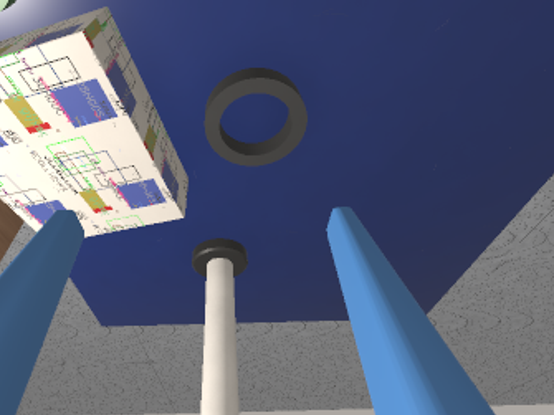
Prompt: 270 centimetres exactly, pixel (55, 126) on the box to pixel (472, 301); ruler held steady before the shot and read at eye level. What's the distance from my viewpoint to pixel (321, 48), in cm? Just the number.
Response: 32.1

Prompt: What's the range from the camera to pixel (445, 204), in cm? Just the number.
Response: 53.6

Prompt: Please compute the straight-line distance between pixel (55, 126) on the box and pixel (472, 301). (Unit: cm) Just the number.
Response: 270

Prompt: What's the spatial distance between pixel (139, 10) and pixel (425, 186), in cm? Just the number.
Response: 43.8

